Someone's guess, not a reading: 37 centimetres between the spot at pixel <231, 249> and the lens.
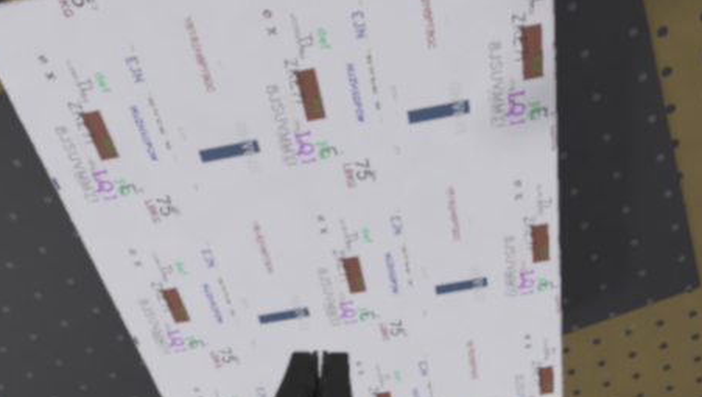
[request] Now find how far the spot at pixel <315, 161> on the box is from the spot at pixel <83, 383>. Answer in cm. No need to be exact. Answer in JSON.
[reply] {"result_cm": 19}
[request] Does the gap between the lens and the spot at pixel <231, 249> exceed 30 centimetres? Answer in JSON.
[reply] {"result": false}
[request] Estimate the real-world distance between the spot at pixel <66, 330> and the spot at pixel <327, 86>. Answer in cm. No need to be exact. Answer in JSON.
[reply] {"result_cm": 19}
